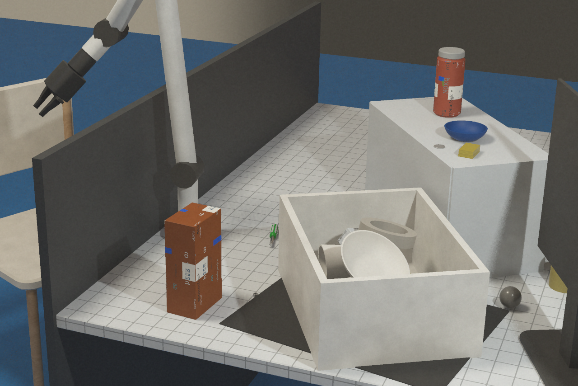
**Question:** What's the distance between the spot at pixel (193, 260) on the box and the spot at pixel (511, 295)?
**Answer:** It's about 2 feet.

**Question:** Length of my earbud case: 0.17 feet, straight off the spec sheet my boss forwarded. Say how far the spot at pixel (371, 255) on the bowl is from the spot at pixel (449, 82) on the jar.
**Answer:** 2 feet or so.

